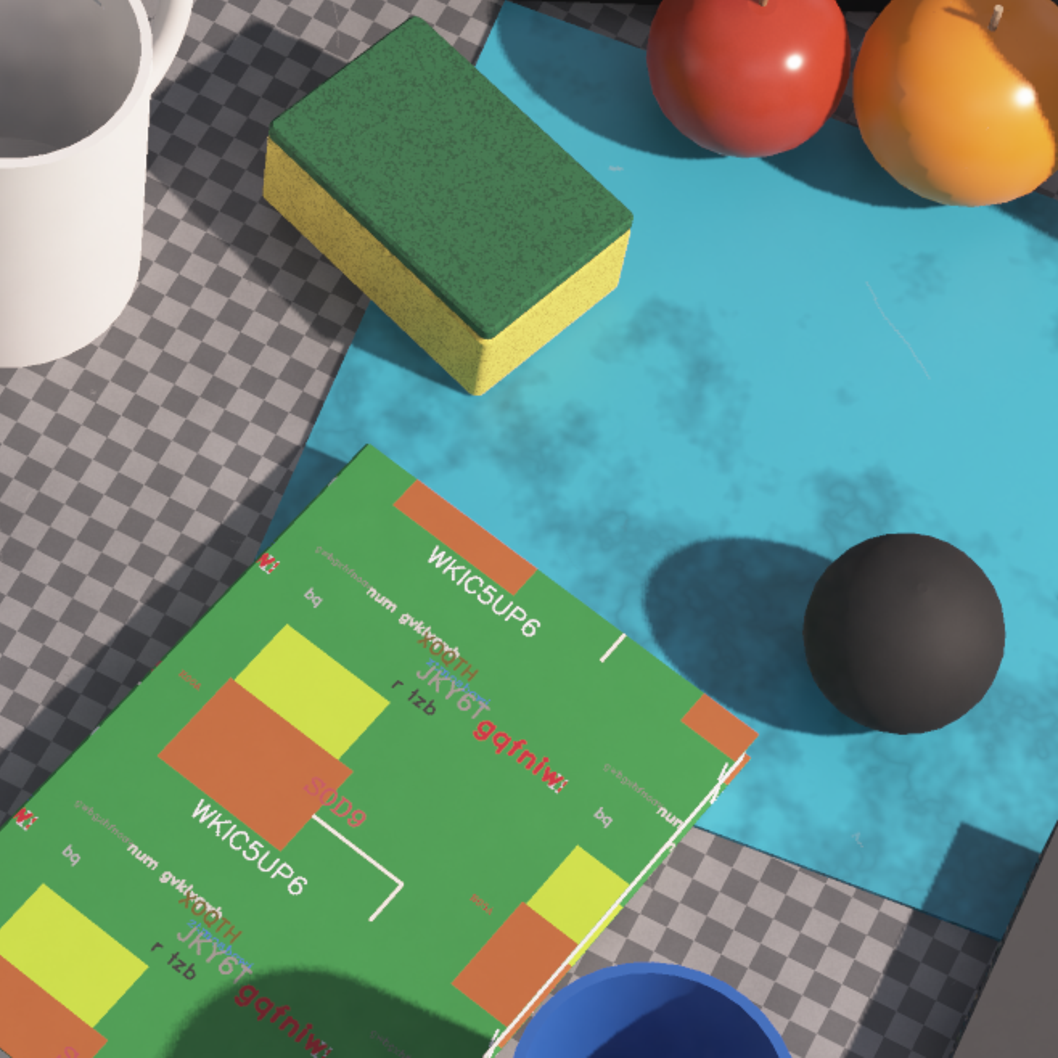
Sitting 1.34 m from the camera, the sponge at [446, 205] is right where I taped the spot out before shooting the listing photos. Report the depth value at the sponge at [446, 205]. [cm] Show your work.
Distance: about 134.0 cm (given)
There's nothing to calculate: the depth is 134.0 cm.
